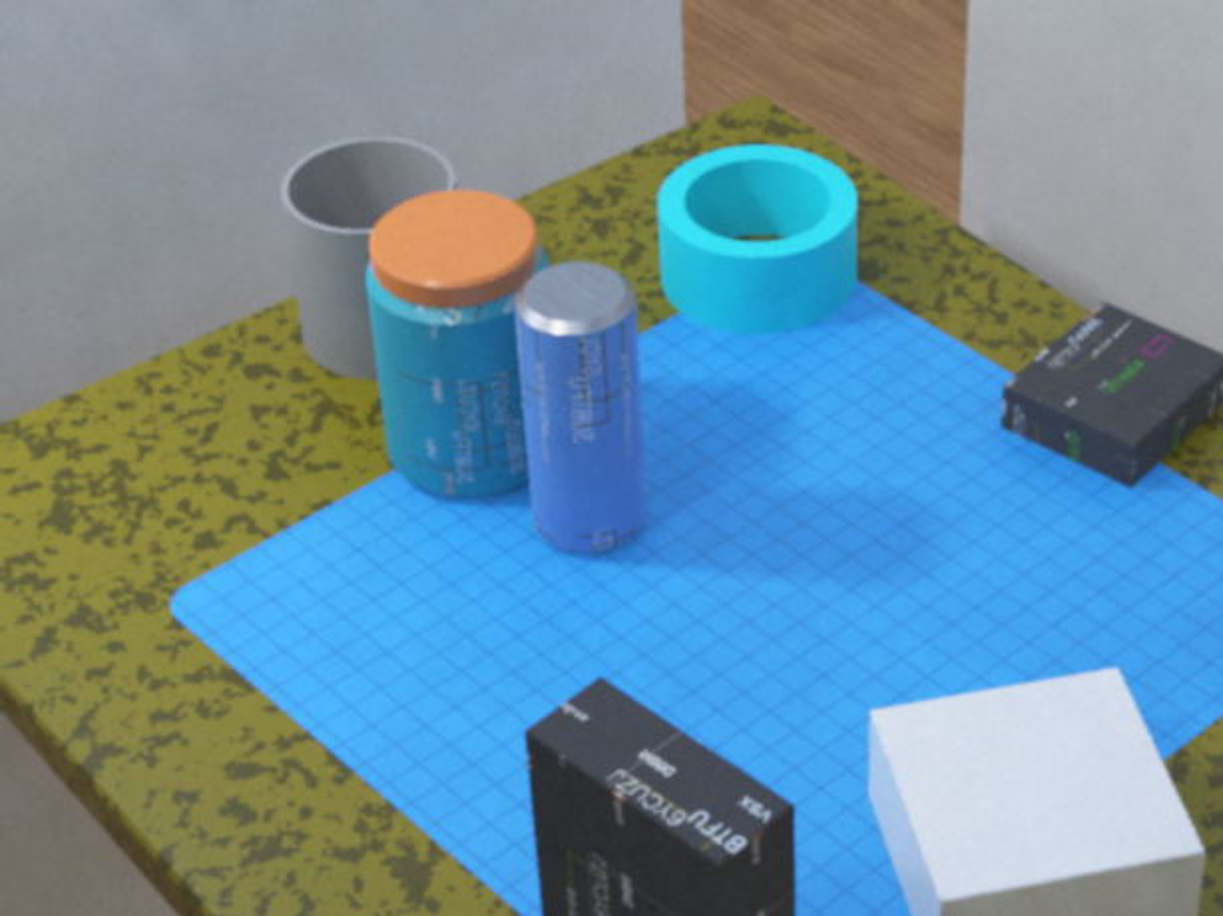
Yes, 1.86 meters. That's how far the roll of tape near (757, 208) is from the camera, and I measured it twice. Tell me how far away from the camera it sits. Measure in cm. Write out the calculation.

Distance from the camera ≈ 186.0 cm (your figure)
There's nothing to calculate: the depth is 186.0 cm.
